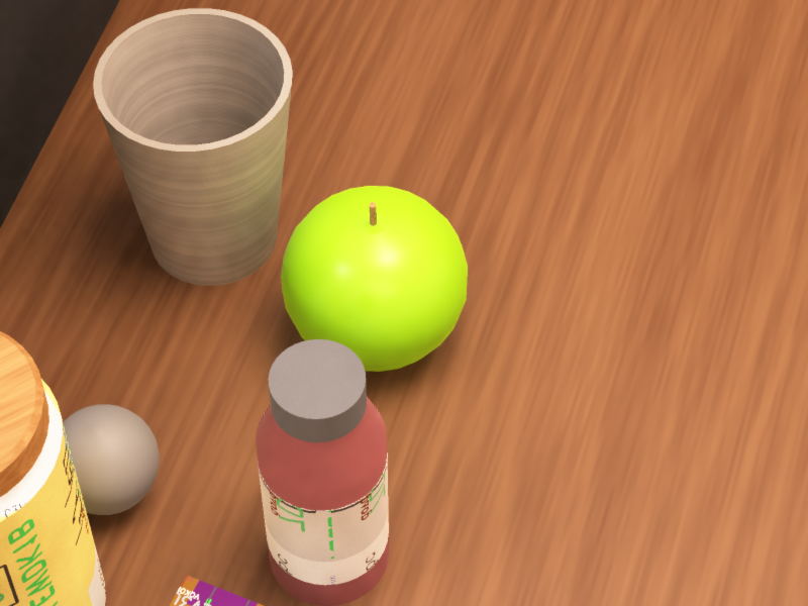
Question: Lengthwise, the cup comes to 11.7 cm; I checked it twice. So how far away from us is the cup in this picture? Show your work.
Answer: Actual size = 11.7 cm (given)
Edge pixels: (167, 12), (262, 264)
Size in pixels = sqrt((262 - 167)**2 + (264 - 12)**2) = 269 px
Focal length ~ 1890 px
Distance from the camera = focal length * actual size / size in pixels = 1890 * 11.7 / 269 = 82.2 cm
